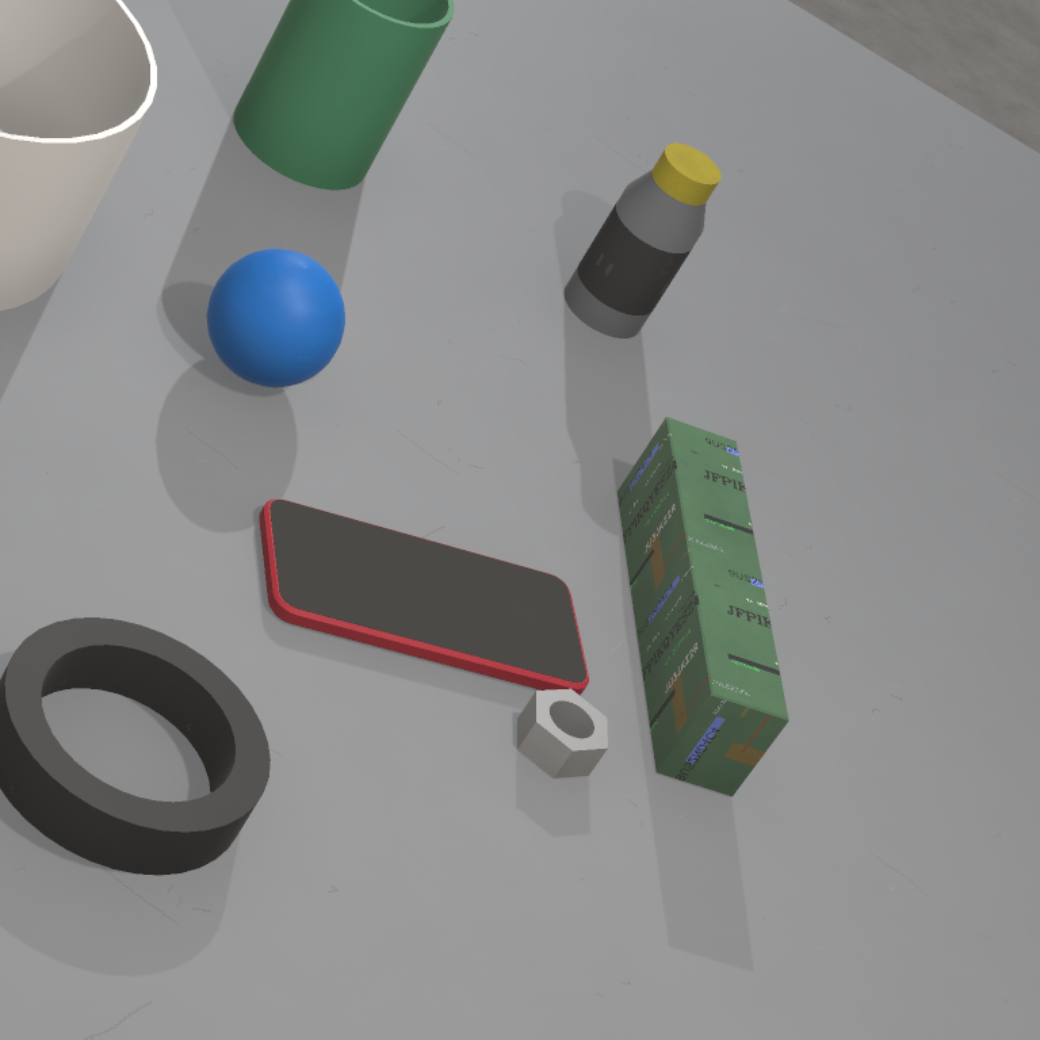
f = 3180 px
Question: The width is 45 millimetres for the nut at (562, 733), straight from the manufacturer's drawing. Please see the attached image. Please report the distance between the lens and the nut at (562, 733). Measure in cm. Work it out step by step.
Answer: Actual span ~ 4.5 cm (from the question)
Endpoints: (526, 705), (597, 761)
Span in the image = sqrt((597 - 526)**2 + (761 - 705)**2) = 90 px
Distance from the camera = focal length * actual span / span in the image = 3180 * 4.5 / 90 = 159.0 cm
